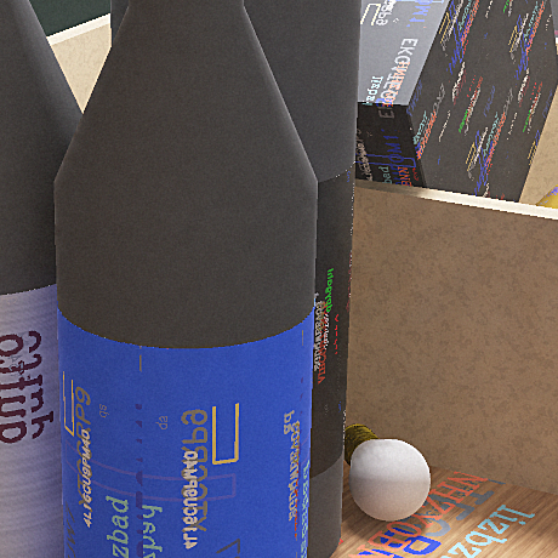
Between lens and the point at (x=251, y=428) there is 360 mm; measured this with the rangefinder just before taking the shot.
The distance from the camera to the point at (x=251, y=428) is 360 mm.
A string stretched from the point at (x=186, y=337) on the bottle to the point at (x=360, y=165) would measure 188 mm.
